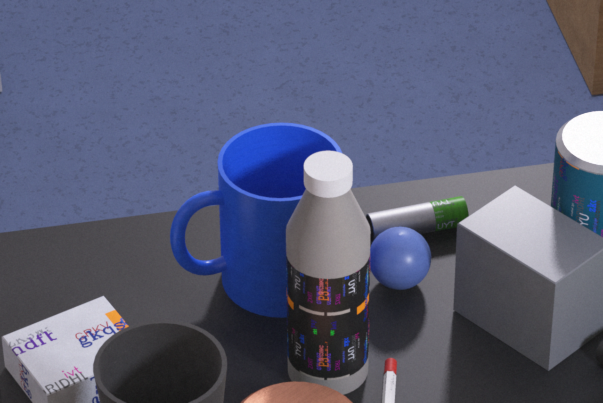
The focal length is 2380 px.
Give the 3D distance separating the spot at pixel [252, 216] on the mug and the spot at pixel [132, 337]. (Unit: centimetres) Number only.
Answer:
16
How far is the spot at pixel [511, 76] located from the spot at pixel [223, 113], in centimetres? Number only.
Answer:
41
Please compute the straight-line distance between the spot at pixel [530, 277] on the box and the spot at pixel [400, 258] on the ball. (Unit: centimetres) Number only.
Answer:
11
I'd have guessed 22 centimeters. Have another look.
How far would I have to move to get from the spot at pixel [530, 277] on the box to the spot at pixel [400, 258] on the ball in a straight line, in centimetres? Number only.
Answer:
11
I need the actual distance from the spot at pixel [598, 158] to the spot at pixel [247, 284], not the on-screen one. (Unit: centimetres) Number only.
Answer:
25
